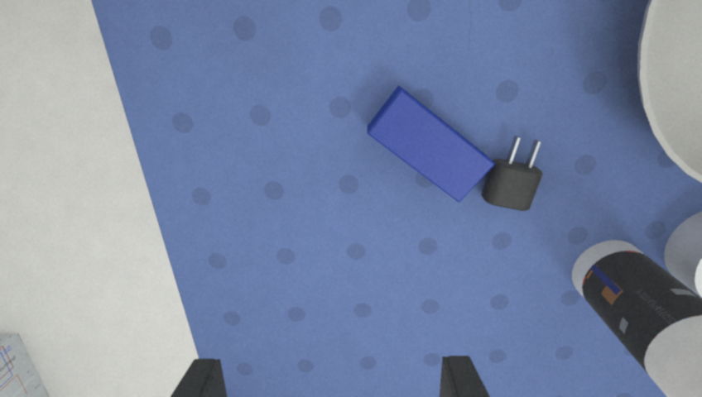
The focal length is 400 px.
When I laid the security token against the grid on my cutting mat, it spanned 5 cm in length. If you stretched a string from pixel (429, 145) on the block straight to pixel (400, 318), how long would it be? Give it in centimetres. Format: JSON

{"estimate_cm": 14.4}

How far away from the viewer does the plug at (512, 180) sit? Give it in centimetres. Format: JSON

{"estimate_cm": 24.6}

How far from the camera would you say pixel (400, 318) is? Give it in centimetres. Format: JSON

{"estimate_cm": 31}

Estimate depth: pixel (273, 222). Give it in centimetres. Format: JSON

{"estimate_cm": 28.5}

